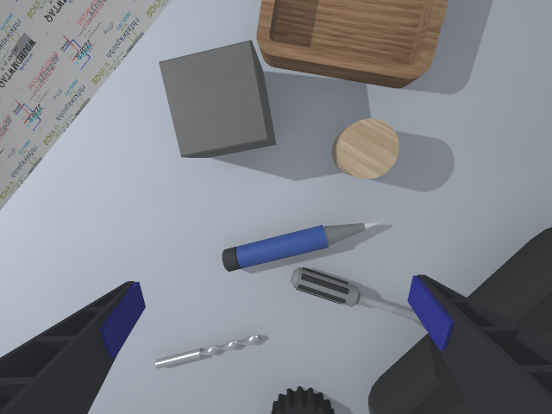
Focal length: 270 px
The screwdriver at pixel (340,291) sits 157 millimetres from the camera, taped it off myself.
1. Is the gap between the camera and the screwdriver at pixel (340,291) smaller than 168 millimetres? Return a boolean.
True
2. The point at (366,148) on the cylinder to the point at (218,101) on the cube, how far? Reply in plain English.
The straight-line distance between the point at (366,148) on the cylinder and the point at (218,101) on the cube is 72 millimetres.
